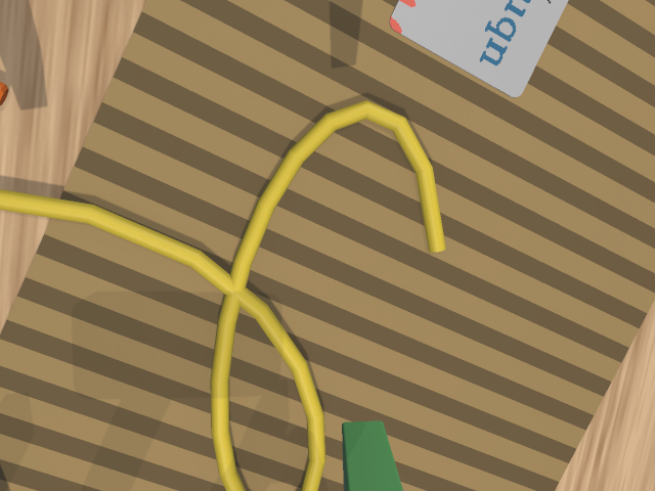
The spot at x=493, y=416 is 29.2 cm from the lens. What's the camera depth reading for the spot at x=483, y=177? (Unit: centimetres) Approximately 27.1 cm.
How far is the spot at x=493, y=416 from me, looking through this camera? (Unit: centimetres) 29.2 cm.
